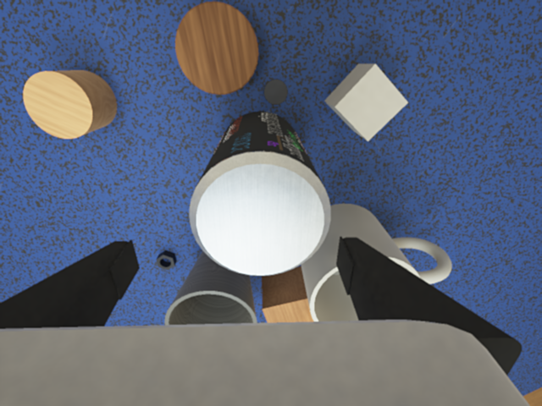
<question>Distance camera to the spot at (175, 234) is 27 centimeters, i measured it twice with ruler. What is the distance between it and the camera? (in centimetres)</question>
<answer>27 cm</answer>
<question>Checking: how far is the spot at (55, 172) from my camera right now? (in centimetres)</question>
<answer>24 cm</answer>
